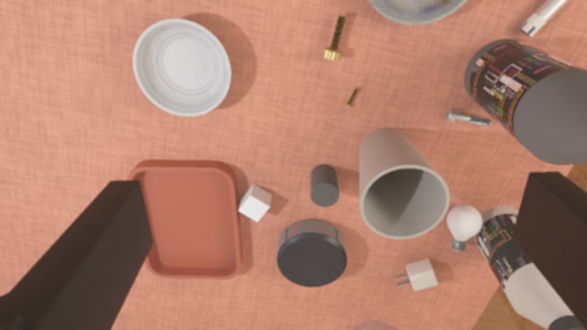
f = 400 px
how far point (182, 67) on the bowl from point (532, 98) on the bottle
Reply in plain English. Close to 0.312 meters.
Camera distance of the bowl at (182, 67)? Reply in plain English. I'd say 0.409 meters.
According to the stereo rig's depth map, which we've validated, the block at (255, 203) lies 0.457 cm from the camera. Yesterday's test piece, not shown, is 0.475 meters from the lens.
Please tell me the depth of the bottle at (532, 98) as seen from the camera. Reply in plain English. Depth: 0.29 meters.
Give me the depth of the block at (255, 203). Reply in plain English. Roughly 0.457 meters. The 0.457 cm figure must have the wrong number or unit.
